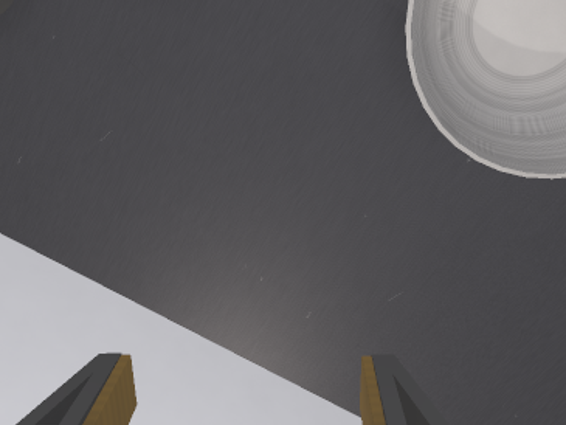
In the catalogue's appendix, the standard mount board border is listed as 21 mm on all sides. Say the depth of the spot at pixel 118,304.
The spot at pixel 118,304 sits about 635 mm away.
